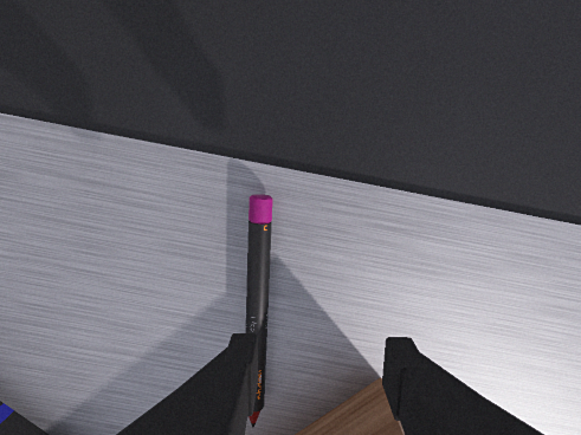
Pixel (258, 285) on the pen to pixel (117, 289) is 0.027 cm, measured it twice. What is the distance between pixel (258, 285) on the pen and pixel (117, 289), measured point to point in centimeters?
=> That 0.027 cm doesn't fit this picture. I'd estimate 7.3 cm.
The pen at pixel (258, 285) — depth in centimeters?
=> 16.8 cm
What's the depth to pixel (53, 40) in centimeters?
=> 16.2 cm
